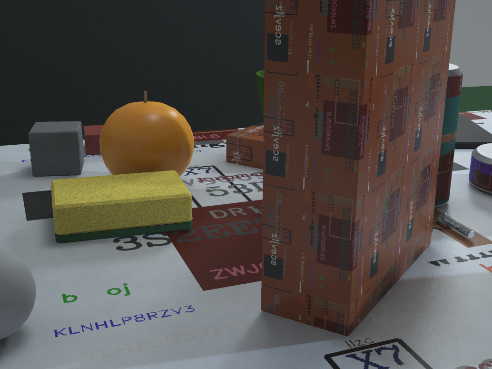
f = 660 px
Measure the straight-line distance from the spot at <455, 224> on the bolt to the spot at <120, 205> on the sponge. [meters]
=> 0.262 m
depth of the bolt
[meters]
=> 0.535 m
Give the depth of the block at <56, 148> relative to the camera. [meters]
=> 0.627 m
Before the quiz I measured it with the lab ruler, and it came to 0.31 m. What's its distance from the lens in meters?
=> 0.31 m
